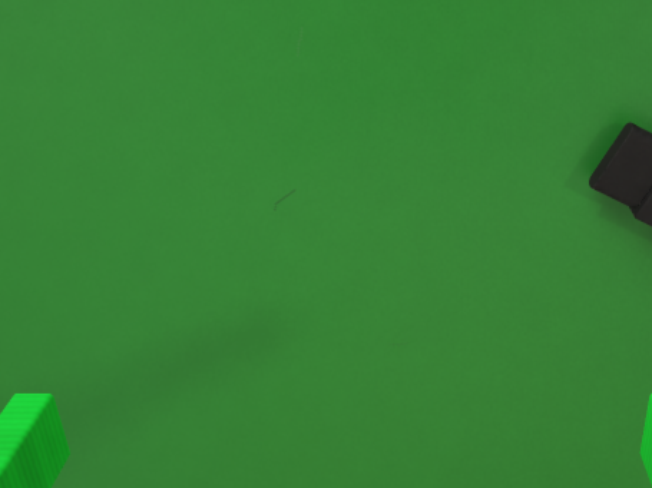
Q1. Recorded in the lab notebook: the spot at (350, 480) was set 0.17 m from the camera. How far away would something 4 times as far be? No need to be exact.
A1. 0.68 m

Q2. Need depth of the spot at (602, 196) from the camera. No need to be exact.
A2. Roughly 0.13 m

